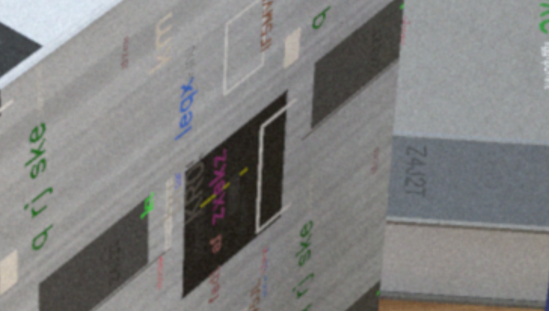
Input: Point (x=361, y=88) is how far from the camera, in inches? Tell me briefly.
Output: Roughly 18 in from the viewpoint.
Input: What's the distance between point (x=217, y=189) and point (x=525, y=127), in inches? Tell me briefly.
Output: I'd say 8.1 in.
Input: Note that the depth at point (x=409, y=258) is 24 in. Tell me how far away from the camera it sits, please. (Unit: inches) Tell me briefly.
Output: The answer is 24 in.
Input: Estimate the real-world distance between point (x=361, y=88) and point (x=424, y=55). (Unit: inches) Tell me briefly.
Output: It comes to 7.4 in.
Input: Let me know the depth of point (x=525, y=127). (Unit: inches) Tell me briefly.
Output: That's 24.5 in.
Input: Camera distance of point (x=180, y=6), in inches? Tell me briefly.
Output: That's 15.7 in.
